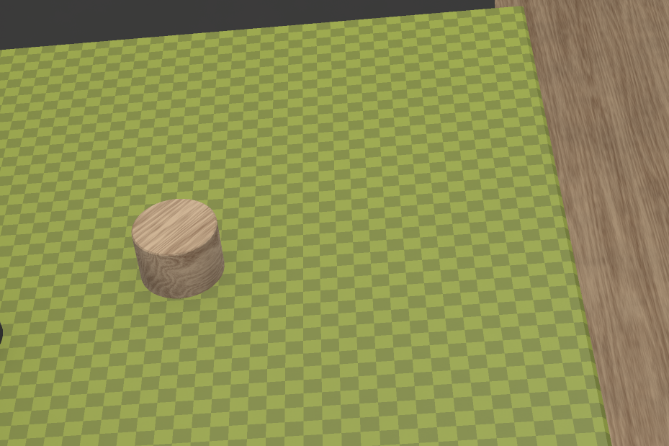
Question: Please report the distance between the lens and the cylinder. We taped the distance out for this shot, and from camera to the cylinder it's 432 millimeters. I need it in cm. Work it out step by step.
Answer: Distance: about 43.2 cm (from the question)
So the depth is 43.2 cm.
